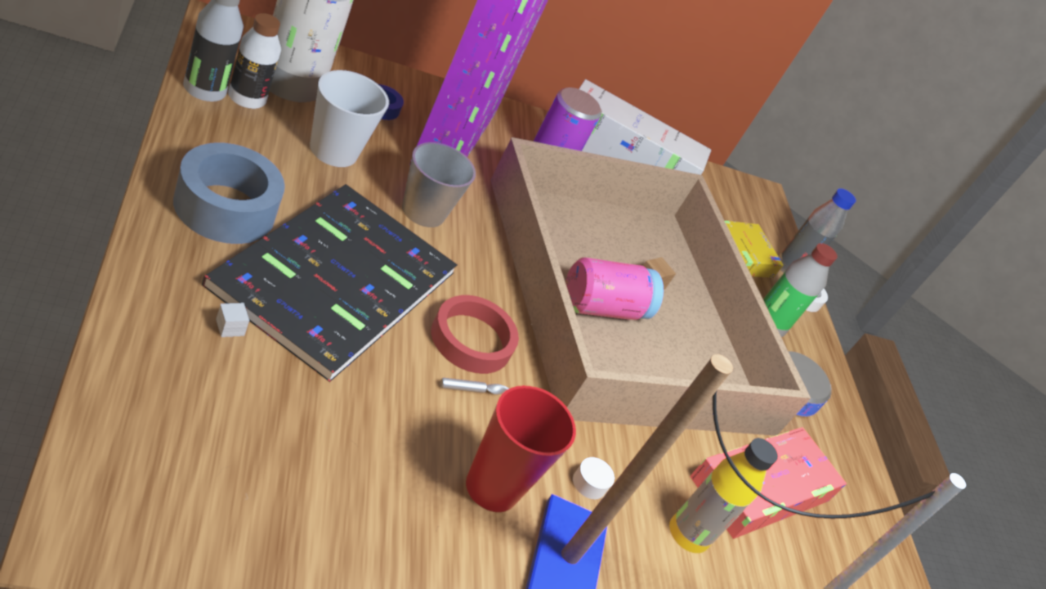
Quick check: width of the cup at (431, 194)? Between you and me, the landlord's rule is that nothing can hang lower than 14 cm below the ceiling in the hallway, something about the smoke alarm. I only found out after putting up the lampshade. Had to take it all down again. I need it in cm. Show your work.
Distance from the camera ≈ 125.7 cm
Endpoints: (410, 167), (457, 201)
Size in pixels = √((457 - 410)² + (201 - 167)²) = 58 px
Focal length ≈ 1050 px
Actual size = distance from the camera × size in pixels / focal length = 125.7 × 58 / 1050 = 6.9 cm
